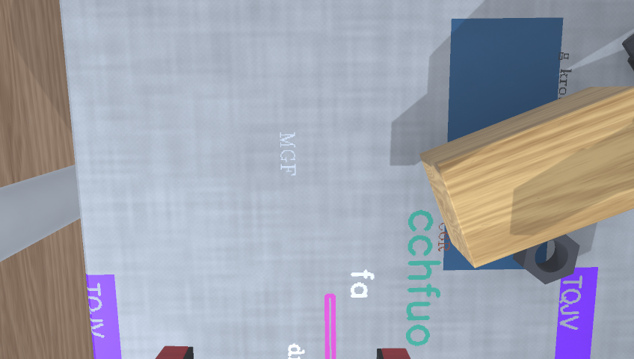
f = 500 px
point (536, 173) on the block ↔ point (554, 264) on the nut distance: 67 mm
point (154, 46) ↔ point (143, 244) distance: 100 mm
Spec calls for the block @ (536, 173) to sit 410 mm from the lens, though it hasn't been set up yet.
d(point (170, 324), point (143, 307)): 17 mm
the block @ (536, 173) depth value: 215 mm
